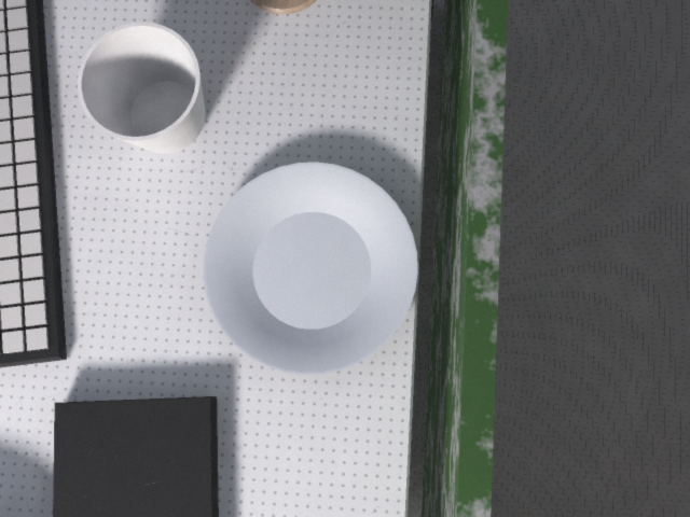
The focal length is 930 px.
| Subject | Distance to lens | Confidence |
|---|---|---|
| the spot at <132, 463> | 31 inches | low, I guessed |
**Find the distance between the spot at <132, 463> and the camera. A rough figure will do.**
Its depth is about 27 inches.

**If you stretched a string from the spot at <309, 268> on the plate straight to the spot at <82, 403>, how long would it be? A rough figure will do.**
They're about 8 inches apart.

